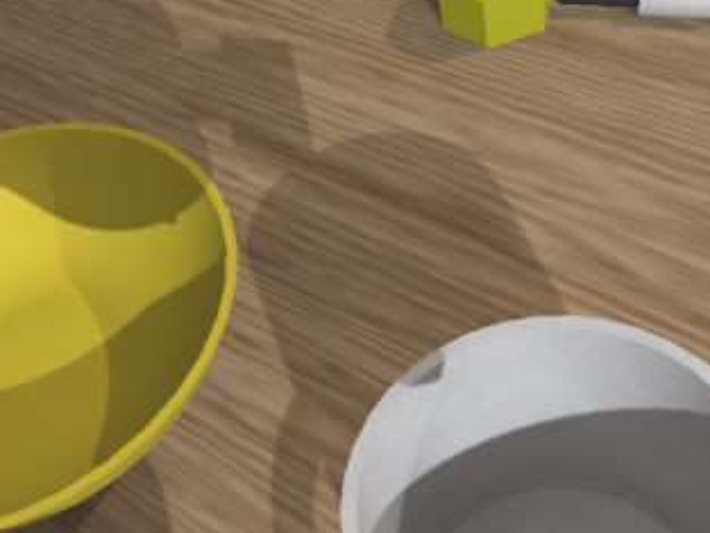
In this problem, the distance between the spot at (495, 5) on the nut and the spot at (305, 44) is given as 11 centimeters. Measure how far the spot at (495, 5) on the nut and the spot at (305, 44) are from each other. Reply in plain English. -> It comes to 11 centimeters.
